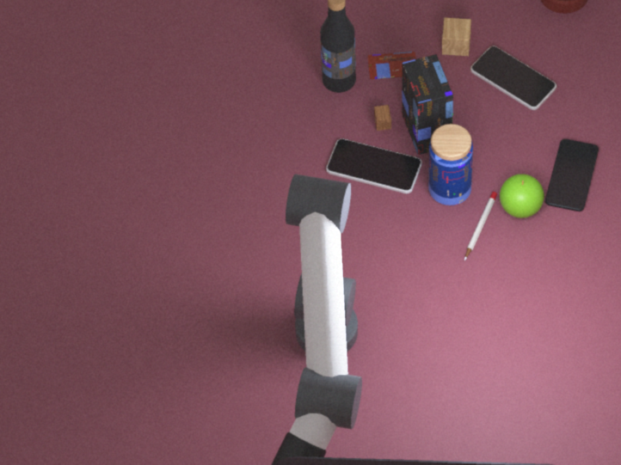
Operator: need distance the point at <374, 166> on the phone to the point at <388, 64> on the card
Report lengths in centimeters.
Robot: Roughly 23 cm.
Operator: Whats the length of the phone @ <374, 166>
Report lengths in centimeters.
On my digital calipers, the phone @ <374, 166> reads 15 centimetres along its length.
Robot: 15 cm.
